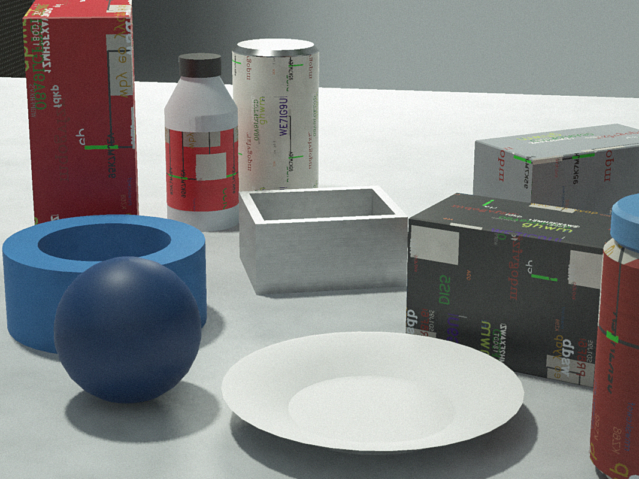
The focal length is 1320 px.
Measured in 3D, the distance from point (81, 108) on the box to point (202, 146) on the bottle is 13.5 centimeters.
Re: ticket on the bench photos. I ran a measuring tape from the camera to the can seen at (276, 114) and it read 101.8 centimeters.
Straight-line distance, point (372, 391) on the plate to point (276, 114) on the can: 38.1 centimeters.
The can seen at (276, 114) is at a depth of 101.8 centimeters.
